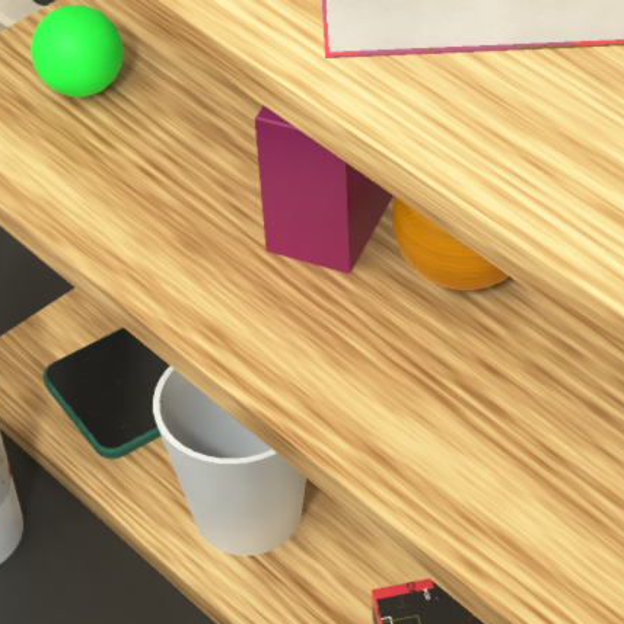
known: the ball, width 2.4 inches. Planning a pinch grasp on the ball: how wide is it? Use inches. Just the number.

2.4

